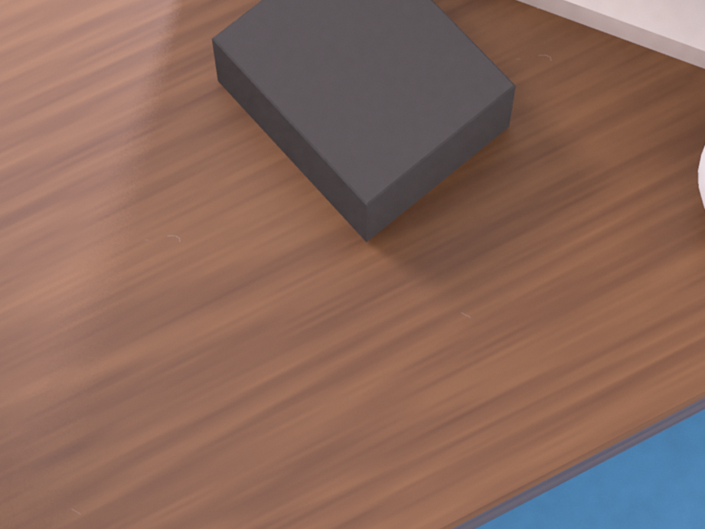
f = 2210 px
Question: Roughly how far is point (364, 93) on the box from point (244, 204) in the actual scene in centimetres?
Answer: 7.8 cm

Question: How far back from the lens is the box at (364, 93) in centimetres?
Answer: 94.5 cm

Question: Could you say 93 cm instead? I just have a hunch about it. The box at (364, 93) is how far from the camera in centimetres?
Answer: 94.5 cm

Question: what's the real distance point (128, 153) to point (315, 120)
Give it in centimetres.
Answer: 9.6 cm

